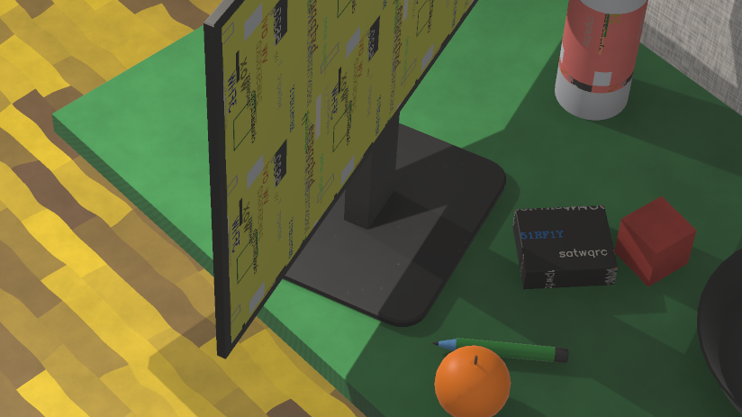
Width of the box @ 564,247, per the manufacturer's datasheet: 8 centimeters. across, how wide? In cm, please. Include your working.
Real size = 8.0 cm (given)
So the width is 8.0 cm.
